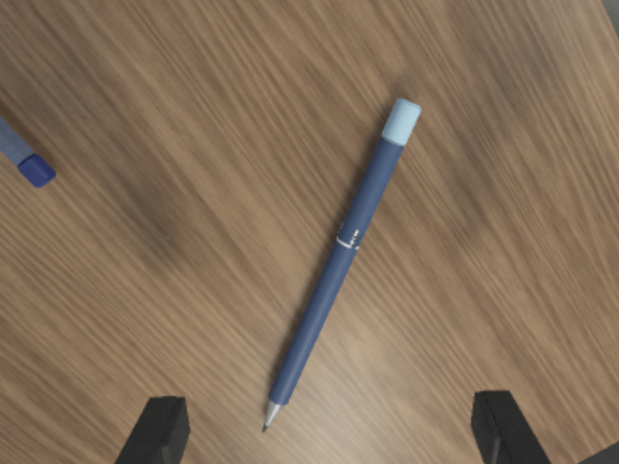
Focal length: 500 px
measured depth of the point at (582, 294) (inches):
7.6
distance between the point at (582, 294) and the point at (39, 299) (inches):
8.2
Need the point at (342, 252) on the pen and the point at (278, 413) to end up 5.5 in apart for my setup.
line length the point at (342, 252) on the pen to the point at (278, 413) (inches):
3
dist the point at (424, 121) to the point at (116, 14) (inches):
4.1
